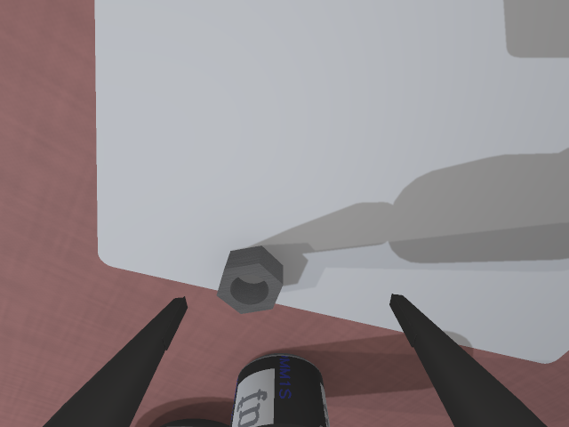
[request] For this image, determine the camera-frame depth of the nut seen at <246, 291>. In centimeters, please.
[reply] 13.9 centimeters.
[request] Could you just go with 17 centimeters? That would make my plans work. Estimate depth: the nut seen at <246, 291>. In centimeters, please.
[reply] 13.9 centimeters.
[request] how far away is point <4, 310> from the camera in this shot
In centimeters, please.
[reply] 15.3 centimeters.
